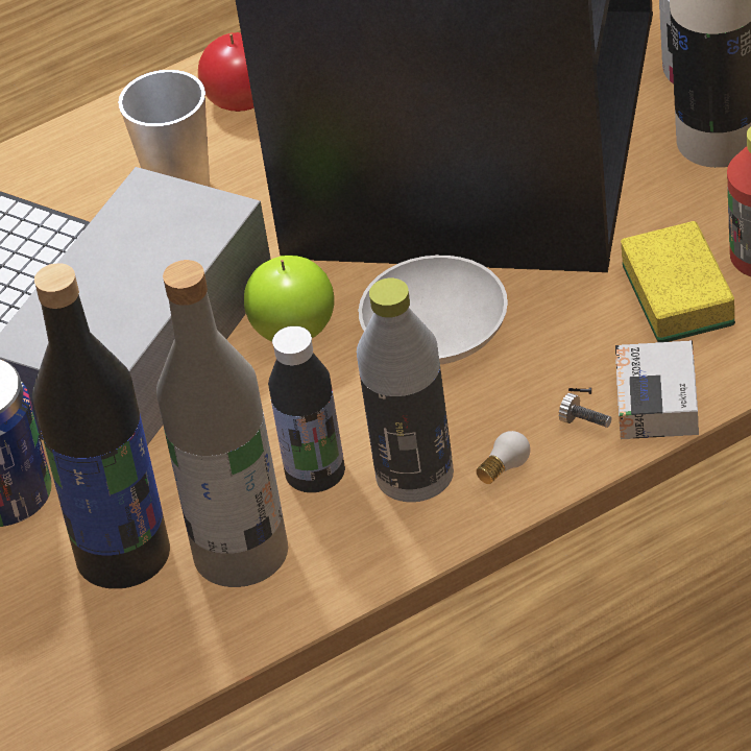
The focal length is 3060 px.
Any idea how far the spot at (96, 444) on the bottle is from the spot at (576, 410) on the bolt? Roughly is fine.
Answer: Close to 41 cm.
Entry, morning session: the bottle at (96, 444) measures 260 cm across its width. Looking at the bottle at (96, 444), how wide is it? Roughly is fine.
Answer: About 7 cm, going by the photo. Is 260 cm a typo?
